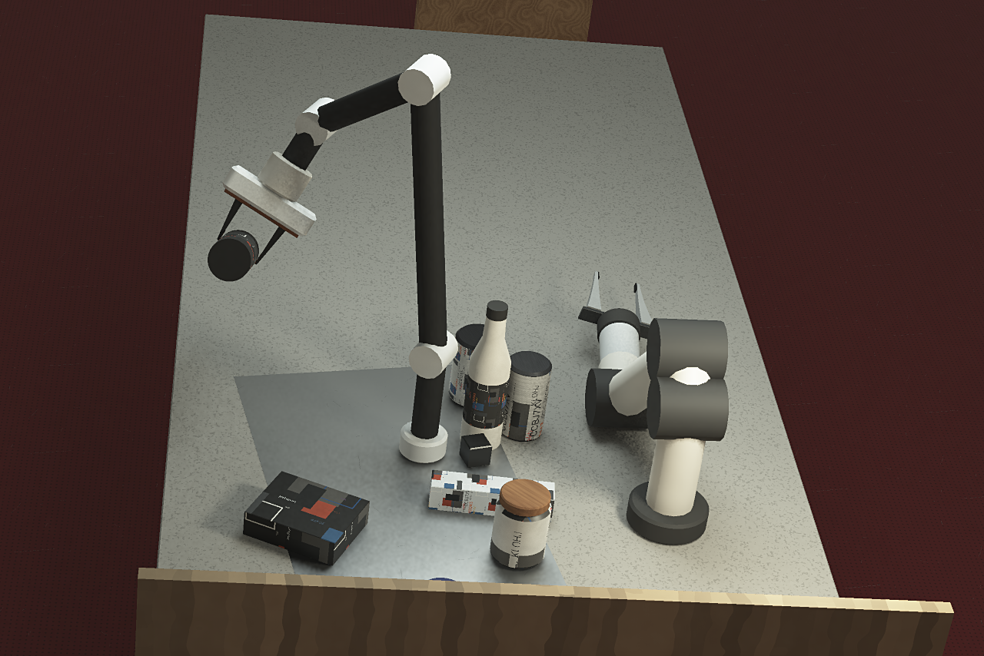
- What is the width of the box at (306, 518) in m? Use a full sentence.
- For the box at (306, 518), the width is 0.15 metres.
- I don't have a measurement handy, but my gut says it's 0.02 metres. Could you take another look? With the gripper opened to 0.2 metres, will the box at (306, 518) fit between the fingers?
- yes
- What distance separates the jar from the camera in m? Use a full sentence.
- Relative to the camera, the jar sits at a depth of 2.98 metres.
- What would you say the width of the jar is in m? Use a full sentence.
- The jar has a width of 0.07 metres.
